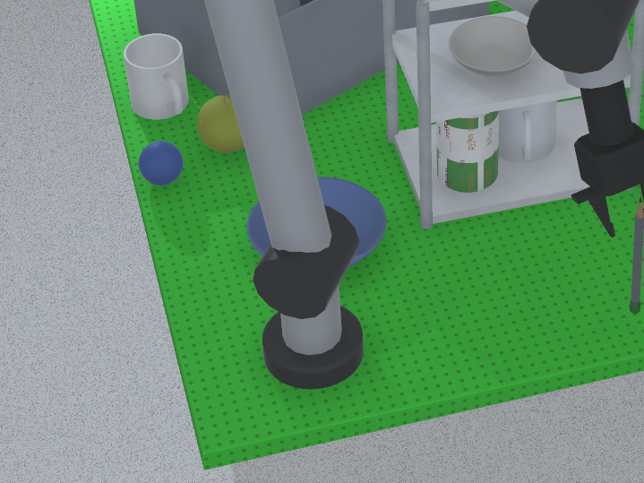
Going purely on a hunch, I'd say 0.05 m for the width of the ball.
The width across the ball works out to 0.06 m.
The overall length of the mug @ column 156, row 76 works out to 0.12 m.
